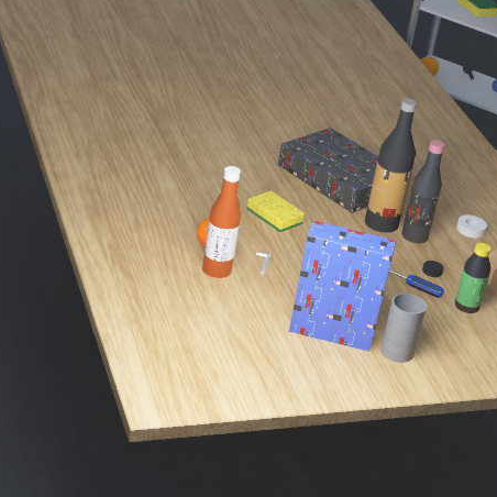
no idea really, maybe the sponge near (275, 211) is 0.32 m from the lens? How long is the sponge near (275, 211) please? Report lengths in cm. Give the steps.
Depth ~ 297.3 cm
Opposite edges: (254, 197), (296, 225)
Apparent span = sqrt((296 - 254)**2 + (225 - 197)**2) = 50 px
Focal length ~ 1390 px
Actual span = depth * apparent span / focal length = 297.3 * 50 / 1390 = 10.7 cm
